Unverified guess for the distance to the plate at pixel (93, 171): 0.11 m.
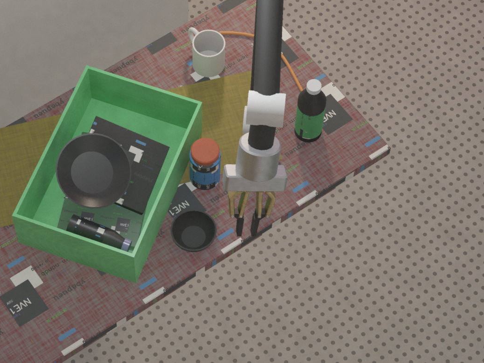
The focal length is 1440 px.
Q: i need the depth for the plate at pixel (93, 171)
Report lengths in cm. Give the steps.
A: True size ≈ 15.3 cm
Opposite edges: (55, 170), (131, 170)
Apparent size = 131 - 55 = 76 px
Distance = focal length * true size / apparent size = 1440 * 15.3 / 76 = 289.9 cm
